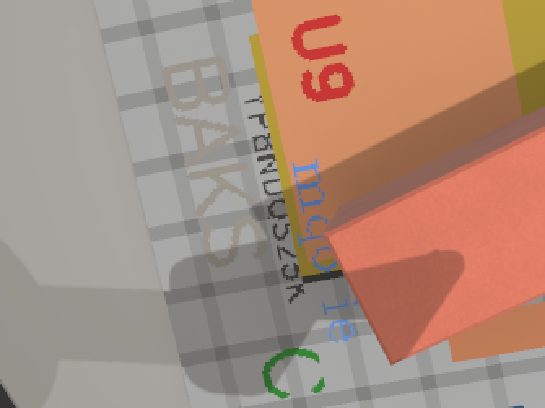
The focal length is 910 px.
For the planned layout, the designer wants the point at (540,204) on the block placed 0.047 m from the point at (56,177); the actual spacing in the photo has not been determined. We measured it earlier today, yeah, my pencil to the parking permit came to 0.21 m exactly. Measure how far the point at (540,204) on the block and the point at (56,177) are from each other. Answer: roughly 0.122 m
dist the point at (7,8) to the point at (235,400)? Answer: roughly 0.113 m
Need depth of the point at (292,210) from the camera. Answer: roughly 0.225 m
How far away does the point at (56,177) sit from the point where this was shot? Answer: roughly 0.235 m
